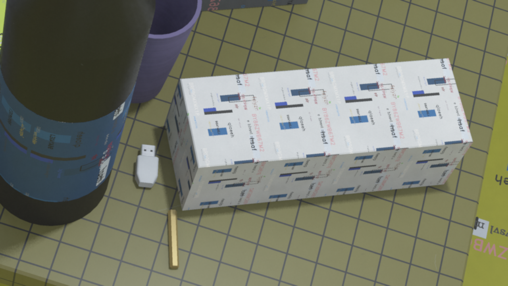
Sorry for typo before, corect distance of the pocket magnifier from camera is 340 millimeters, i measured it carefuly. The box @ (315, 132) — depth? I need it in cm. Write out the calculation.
Physical size ≈ 9.8 cm
Endpoints: (312, 68), (325, 196)
Size in the image = √((325 − 312)² + (196 − 68)²) = 129 px
Focal length ≈ 1570 px
Depth = focal length × physical size ÷ size in the image = 1570 × 9.8 ÷ 129 = 119.3 cm
